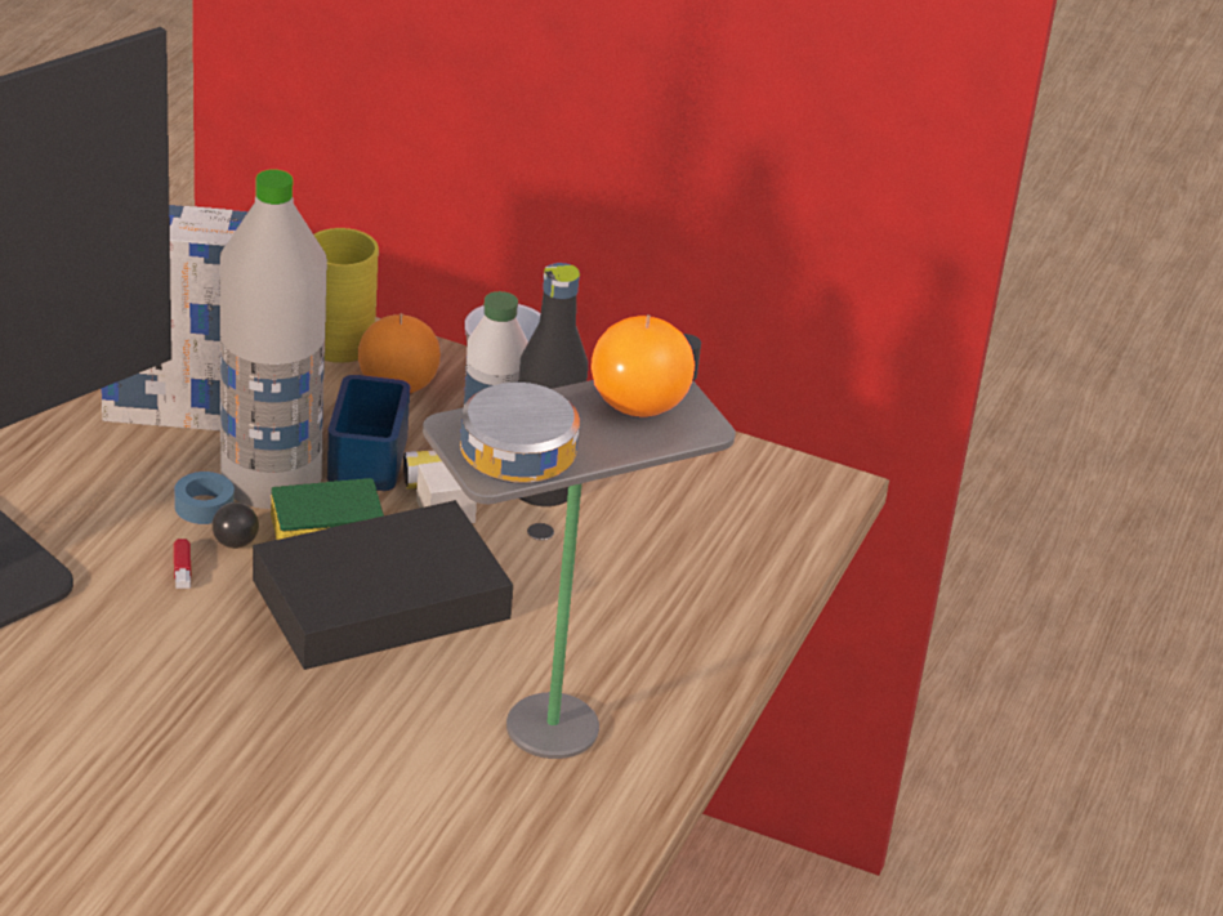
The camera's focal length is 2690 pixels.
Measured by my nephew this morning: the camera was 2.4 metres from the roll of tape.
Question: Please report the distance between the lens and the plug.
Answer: About 2.3 metres

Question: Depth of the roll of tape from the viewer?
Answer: 2.4 metres

